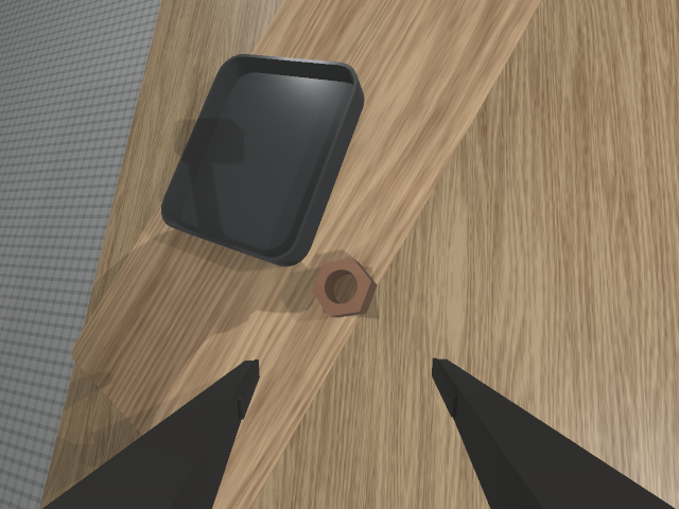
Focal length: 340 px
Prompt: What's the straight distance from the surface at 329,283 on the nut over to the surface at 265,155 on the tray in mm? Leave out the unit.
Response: 137

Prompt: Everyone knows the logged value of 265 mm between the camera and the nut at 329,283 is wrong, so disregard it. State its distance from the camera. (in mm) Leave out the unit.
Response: 253

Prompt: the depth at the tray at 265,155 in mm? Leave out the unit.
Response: 308

